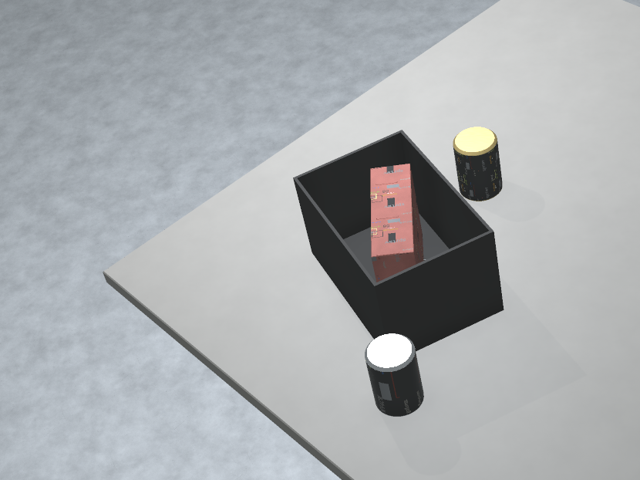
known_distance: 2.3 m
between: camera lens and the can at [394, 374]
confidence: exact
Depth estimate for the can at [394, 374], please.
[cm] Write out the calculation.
Depth: about 230.0 cm, as given
There's nothing to calculate: the depth is 230.0 cm.
